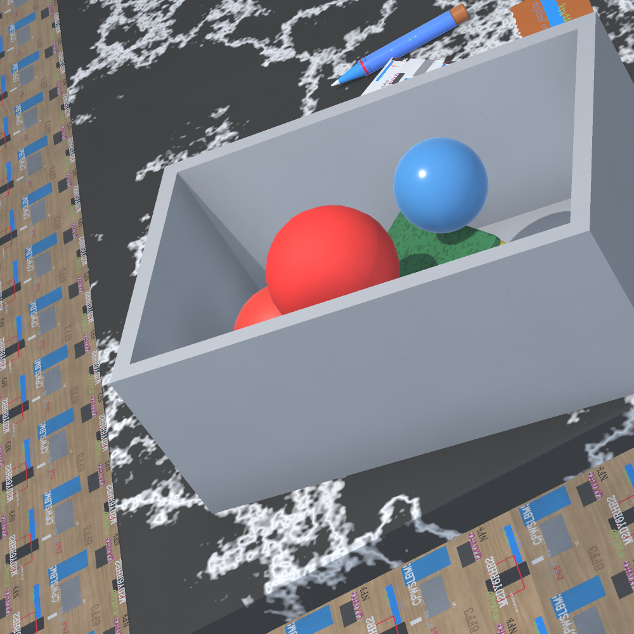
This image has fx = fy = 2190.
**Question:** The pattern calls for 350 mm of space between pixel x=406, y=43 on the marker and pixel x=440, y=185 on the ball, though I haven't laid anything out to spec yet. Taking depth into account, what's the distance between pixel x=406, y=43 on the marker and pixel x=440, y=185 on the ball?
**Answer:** About 348 mm

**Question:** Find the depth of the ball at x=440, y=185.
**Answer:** About 1268 mm

